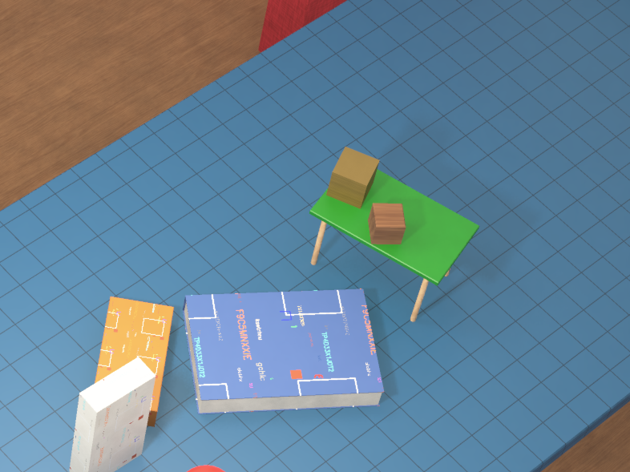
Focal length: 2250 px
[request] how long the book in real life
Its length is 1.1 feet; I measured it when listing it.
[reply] 1.1 feet
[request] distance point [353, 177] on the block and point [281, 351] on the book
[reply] 1.1 feet
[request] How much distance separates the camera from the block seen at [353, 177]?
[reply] 13.2 feet
